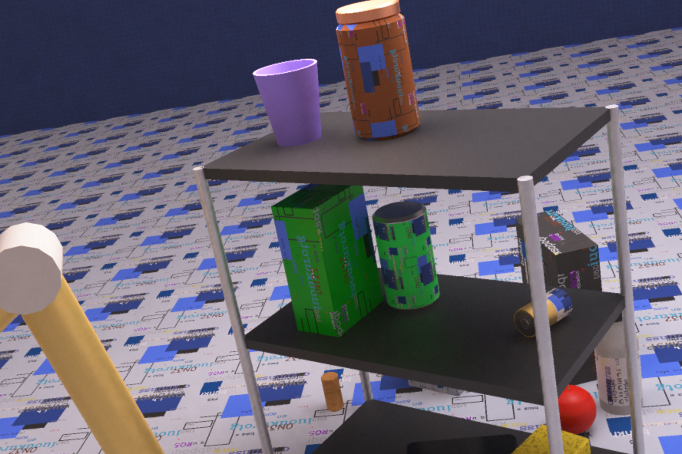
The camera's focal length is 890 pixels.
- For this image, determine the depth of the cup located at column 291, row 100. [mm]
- 1012 mm
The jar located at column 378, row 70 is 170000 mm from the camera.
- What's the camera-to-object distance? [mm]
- It looks closer to 955 mm, so I'd double-check that 170000 mm.
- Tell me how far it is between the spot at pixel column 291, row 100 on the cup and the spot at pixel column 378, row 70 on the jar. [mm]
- 115 mm
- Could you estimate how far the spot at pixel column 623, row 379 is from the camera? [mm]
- 1191 mm
